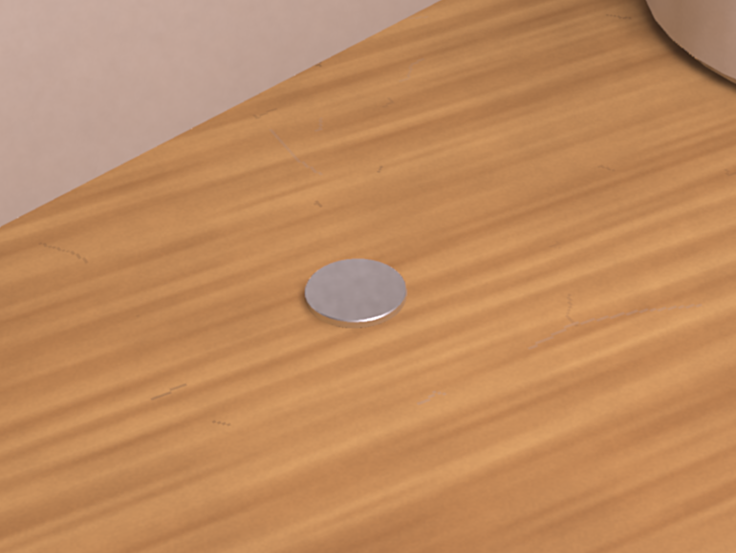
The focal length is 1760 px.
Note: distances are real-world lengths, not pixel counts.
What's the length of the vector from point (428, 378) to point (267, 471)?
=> Approx. 1.5 inches
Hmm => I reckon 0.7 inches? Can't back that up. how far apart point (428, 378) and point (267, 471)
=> Approx. 1.5 inches
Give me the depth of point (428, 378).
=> Approx. 13.1 inches
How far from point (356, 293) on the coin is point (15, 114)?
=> Approx. 3.2 inches
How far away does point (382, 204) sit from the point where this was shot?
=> Approx. 14.9 inches
